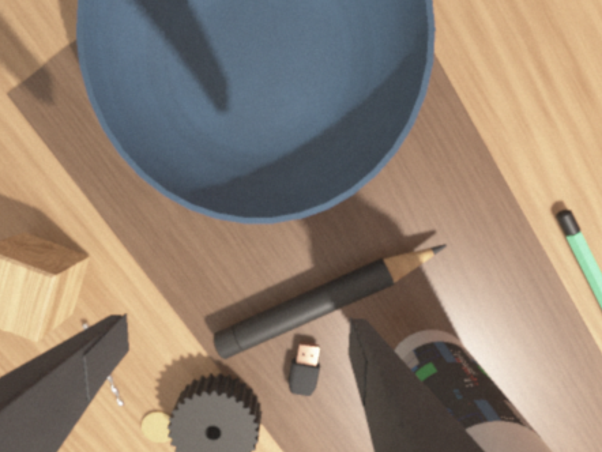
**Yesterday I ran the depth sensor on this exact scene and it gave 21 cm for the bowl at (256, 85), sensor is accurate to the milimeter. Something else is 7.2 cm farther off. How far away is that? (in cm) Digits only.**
28.2

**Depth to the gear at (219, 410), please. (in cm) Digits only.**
22.7

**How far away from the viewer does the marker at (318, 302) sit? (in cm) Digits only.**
22

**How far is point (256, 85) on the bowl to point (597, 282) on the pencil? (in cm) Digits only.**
20.5

